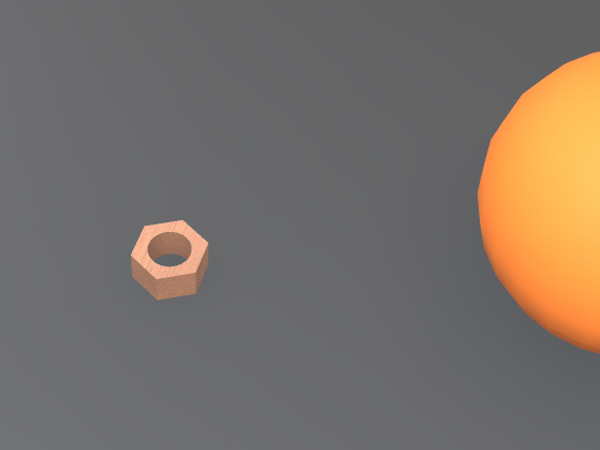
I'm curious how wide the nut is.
2.1 cm
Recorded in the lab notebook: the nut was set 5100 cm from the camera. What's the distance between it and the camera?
It looks closer to 38.5 cm, so I'd double-check that 5100 cm.
